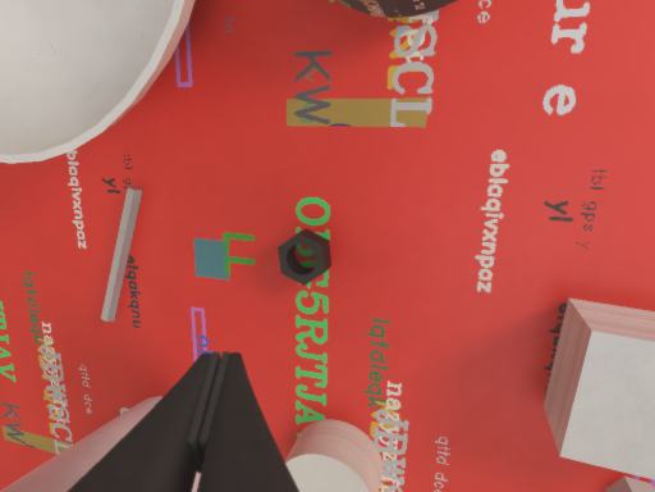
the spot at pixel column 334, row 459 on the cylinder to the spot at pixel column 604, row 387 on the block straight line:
10.3 cm
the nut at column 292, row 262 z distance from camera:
18.1 cm
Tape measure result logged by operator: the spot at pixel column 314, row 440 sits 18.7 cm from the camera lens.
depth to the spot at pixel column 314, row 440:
18.7 cm
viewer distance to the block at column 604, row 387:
13.3 cm
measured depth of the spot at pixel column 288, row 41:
16.6 cm
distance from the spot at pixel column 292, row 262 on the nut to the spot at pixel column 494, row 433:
11 cm
